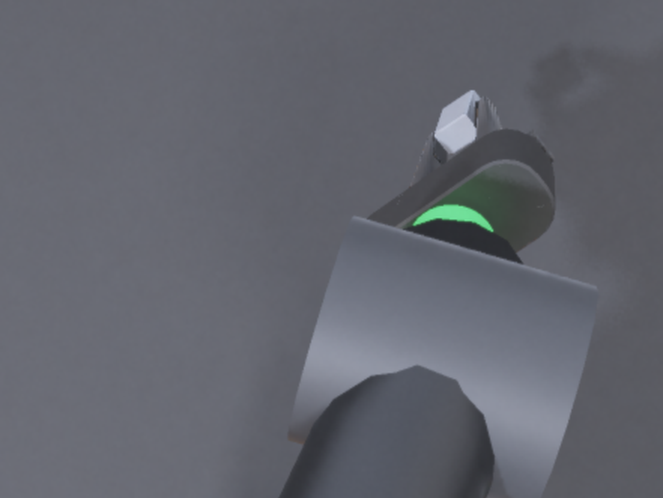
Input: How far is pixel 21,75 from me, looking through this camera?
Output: 134.4 cm
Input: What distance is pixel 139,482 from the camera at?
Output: 131.3 cm
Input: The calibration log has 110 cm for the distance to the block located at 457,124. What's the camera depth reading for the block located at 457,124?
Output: 110 cm
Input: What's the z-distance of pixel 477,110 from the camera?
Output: 109.9 cm
